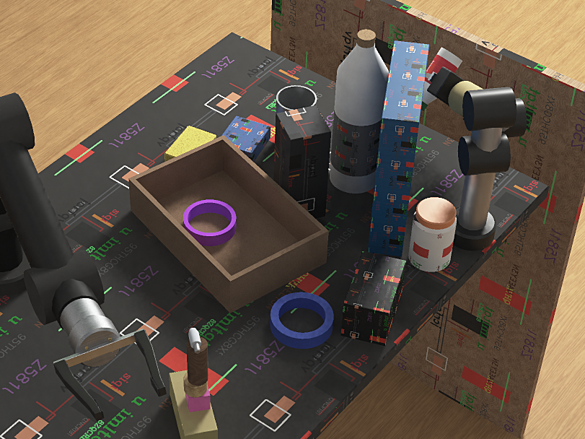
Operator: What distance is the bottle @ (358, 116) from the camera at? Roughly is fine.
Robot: 231 cm
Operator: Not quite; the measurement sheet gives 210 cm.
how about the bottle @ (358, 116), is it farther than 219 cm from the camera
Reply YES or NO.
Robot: NO
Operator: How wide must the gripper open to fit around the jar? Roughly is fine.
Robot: 6 cm
